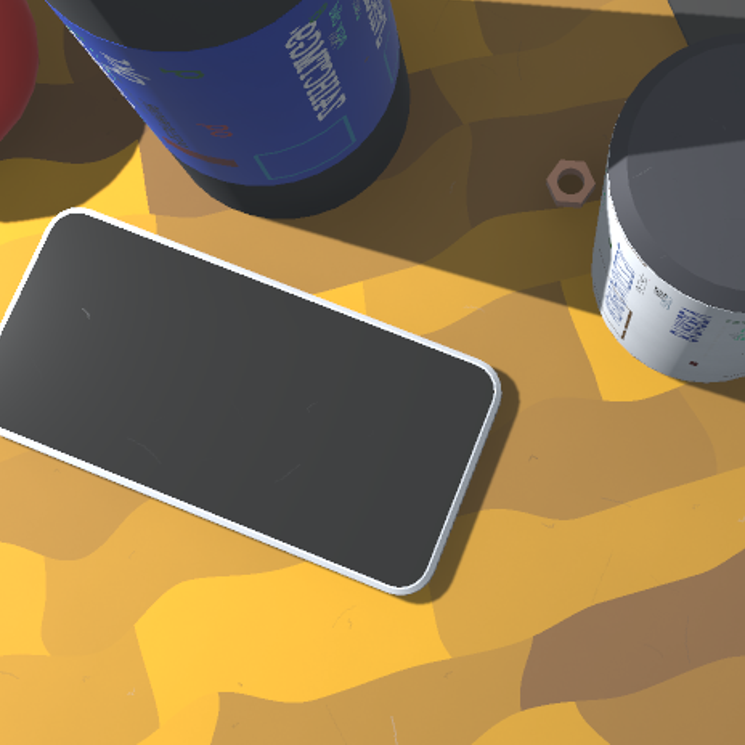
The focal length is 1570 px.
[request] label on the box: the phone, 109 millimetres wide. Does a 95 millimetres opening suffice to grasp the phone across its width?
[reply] no
